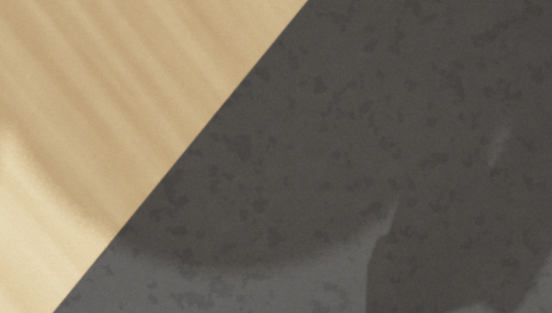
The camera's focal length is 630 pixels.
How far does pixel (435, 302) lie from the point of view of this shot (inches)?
6 inches

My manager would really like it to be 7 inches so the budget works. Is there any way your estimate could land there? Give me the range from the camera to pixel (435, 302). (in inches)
6 inches

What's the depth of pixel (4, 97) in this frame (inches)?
5 inches

